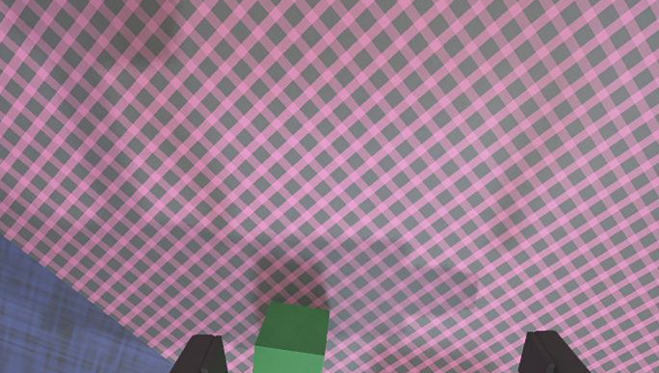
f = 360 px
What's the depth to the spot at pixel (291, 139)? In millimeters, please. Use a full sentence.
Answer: Seen from the camera, the spot at pixel (291, 139) lies at a depth of 141 mm.
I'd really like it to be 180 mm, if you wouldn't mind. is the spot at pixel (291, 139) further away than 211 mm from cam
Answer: No
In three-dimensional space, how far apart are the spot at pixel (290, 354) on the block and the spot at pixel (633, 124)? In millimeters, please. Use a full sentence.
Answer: Going straight from the spot at pixel (290, 354) on the block to the spot at pixel (633, 124) covers 157 mm.
